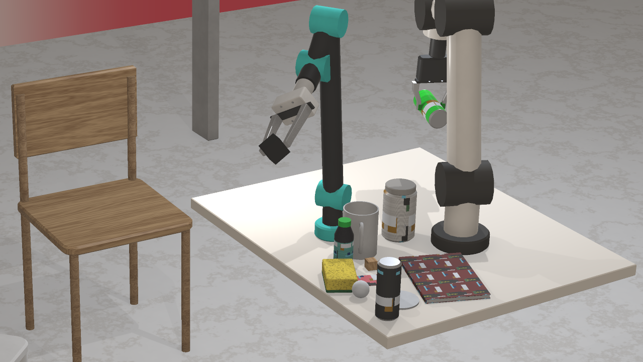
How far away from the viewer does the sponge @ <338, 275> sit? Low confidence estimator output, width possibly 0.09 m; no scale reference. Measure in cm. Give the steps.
Physical size ≈ 7.7 cm
Edge pixels: (322, 275), (356, 275)
Size in the image = 356 - 322 = 34 px
Focal length ≈ 1610 px
Depth = focal length × physical size / size in the image = 1610 × 7.7 / 34 = 364.6 cm
